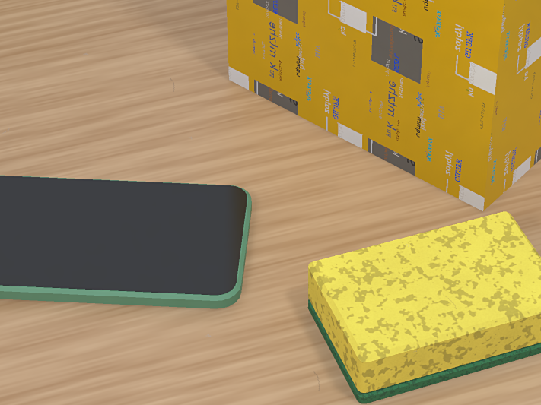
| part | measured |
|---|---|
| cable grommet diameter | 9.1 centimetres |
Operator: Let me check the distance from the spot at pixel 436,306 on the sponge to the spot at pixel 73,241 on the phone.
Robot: 17.2 centimetres
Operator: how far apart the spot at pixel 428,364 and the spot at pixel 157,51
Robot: 26.8 centimetres
